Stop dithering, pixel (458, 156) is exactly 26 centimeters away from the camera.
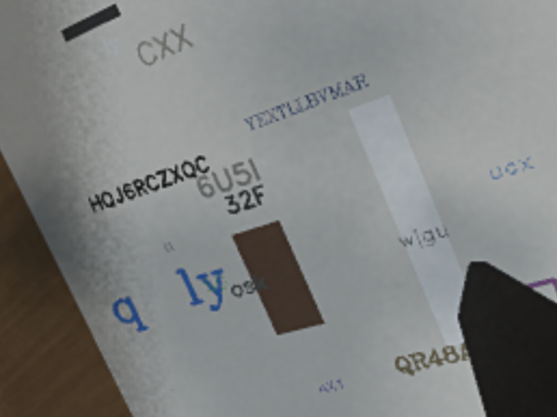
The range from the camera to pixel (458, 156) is 26 centimeters.
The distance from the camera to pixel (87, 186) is 30.1 centimeters.
